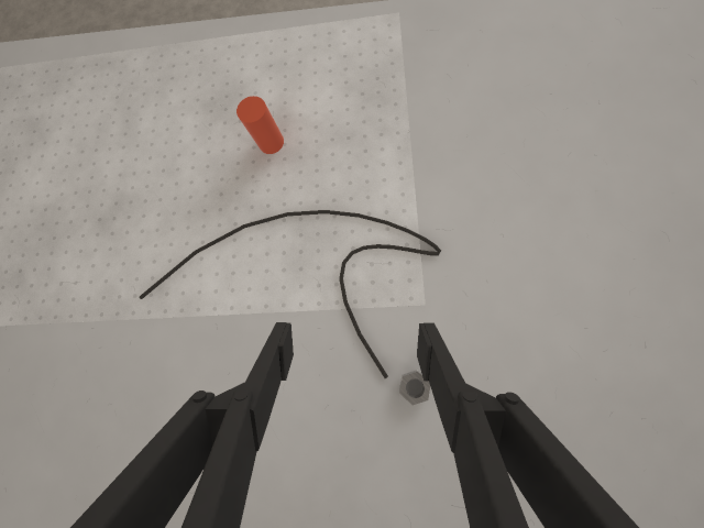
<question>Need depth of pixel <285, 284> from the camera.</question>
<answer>about 25.3 cm</answer>
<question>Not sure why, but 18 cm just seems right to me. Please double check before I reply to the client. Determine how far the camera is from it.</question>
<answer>about 25.3 cm</answer>
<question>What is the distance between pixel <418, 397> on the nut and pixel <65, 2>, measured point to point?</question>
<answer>about 260.3 cm</answer>
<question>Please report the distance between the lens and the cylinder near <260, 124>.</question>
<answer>about 24.3 cm</answer>
